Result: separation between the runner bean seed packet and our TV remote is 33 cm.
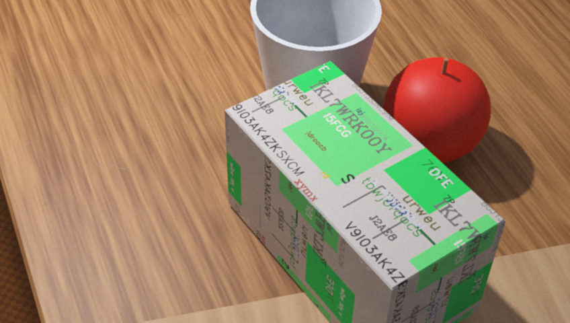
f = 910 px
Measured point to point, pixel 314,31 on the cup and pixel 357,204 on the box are 17.7 cm apart.
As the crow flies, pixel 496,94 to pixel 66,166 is 26.9 cm.
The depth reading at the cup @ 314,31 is 56.2 cm.
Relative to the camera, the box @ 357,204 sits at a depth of 41.7 cm.
